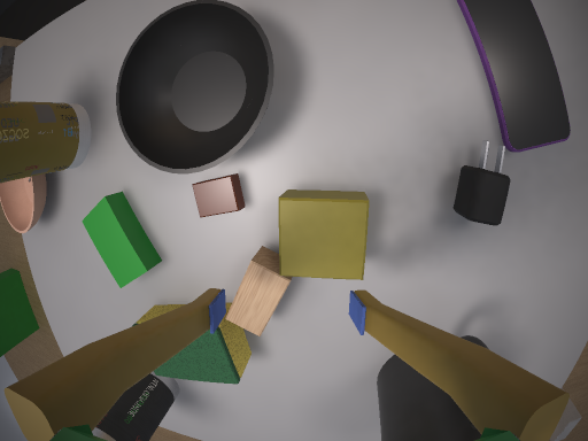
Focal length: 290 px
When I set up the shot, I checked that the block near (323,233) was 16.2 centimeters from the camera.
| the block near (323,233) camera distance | 16.2 centimeters. |
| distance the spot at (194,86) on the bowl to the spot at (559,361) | 44.7 centimeters. |
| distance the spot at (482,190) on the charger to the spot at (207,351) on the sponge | 21.7 centimeters. |
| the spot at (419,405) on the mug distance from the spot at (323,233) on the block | 13.4 centimeters. |
